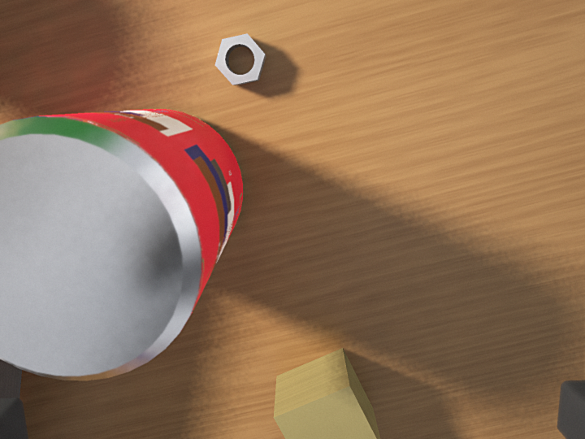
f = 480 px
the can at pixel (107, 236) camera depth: 12.2 cm
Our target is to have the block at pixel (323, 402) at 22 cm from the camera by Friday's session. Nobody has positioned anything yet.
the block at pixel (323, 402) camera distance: 21.9 cm
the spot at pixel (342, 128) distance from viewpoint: 22.3 cm
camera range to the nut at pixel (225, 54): 20.6 cm
